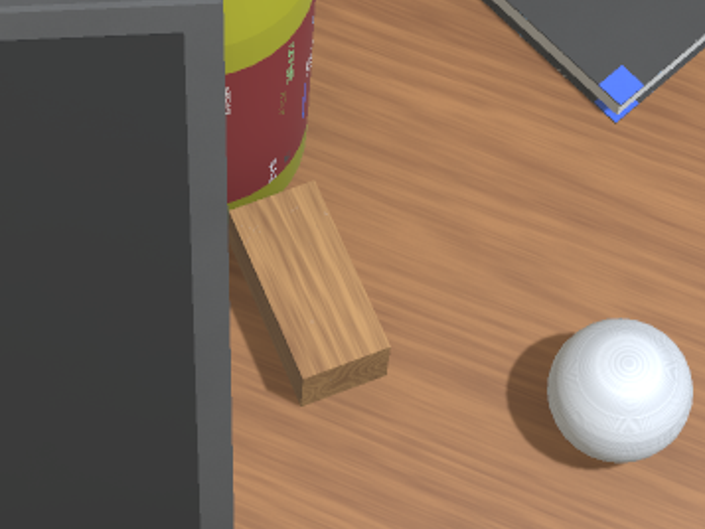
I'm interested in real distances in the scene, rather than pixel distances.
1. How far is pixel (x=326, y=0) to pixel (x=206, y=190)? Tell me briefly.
~0.203 metres
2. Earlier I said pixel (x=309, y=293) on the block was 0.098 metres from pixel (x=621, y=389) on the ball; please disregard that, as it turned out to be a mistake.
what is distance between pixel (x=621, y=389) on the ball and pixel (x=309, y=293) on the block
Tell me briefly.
Just about 0.092 metres.
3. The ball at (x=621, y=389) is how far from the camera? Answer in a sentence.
I'd say 0.777 metres.
